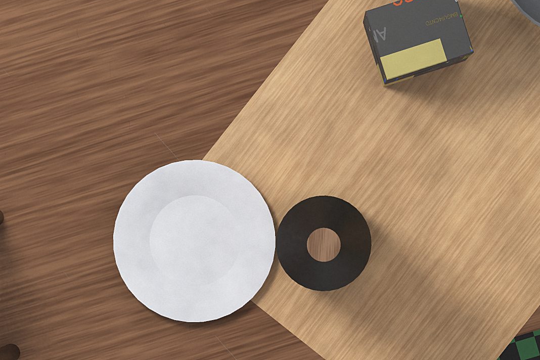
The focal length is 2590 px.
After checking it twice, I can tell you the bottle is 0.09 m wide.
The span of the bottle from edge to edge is 0.09 m.
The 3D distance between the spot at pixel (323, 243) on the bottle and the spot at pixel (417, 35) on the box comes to 0.27 m.
